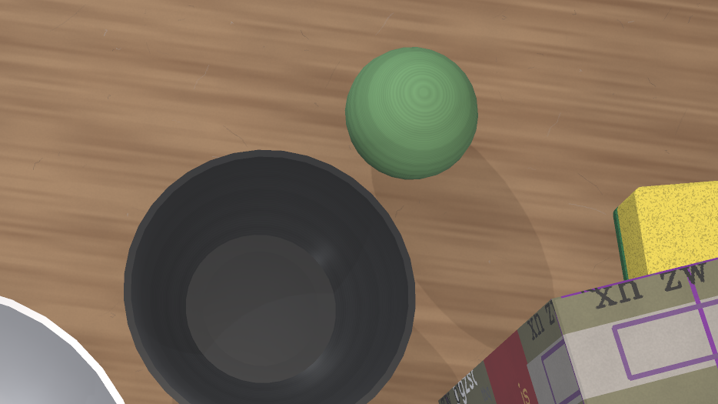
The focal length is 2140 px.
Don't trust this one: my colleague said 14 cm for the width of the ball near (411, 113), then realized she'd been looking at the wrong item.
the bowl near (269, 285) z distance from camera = 91.4 cm
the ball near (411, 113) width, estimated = 5.6 cm
